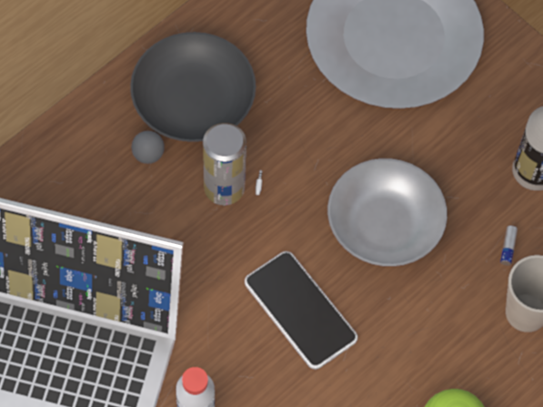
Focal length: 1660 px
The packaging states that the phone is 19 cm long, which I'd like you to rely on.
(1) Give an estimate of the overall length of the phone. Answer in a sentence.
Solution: The stated value is 19 cm.
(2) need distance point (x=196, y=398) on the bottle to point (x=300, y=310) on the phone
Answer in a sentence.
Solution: I get 27 cm.
